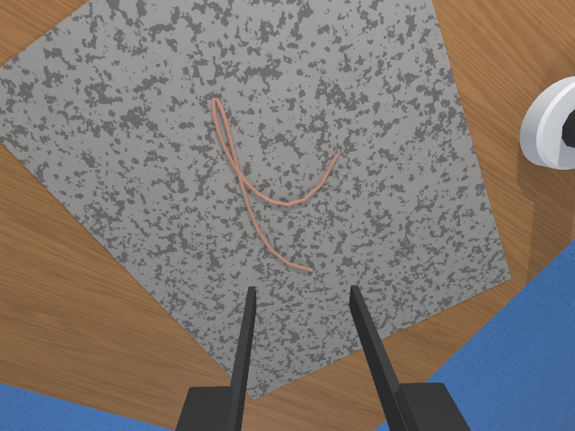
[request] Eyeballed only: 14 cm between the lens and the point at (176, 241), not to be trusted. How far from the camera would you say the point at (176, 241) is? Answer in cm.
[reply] About 30 cm
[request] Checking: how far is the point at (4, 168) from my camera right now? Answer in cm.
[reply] About 26 cm
